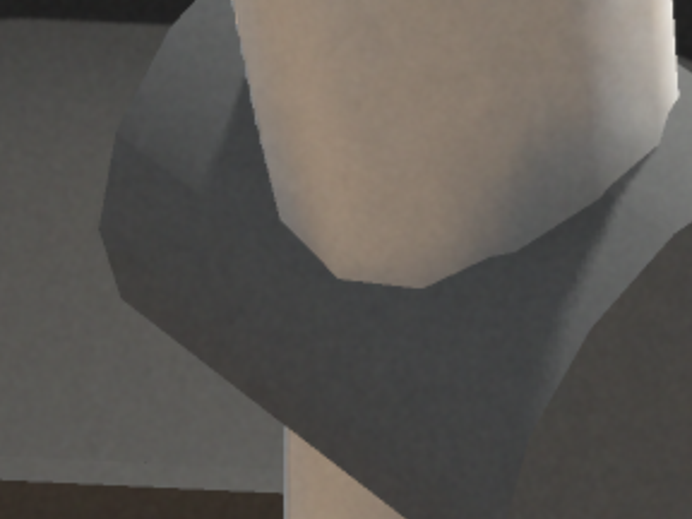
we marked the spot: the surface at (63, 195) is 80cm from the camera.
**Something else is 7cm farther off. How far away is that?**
87cm.

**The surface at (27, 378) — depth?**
76.2cm.

